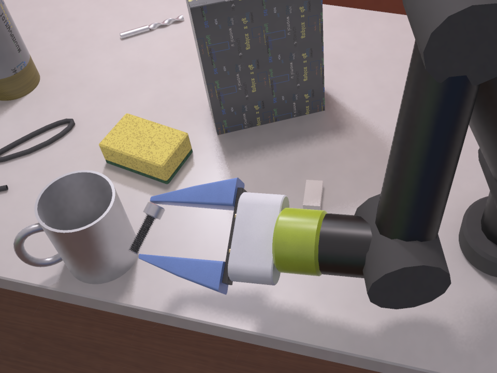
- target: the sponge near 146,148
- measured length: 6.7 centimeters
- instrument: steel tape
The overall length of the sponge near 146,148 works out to 6.7 centimeters.
